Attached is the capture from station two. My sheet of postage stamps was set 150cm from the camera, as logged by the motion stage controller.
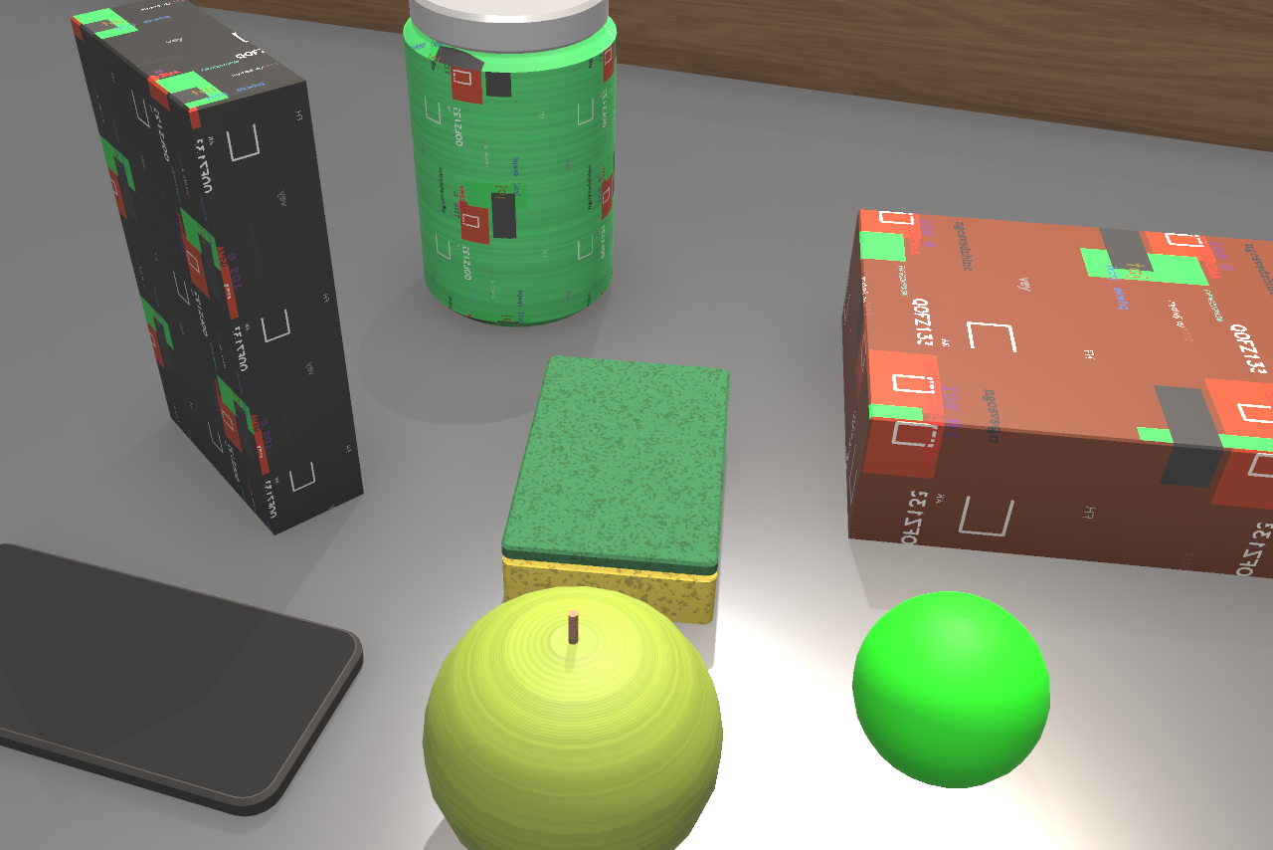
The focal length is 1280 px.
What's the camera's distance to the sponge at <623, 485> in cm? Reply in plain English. About 44.3 centimeters.
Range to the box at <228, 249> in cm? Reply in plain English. Its depth is about 39 centimeters.
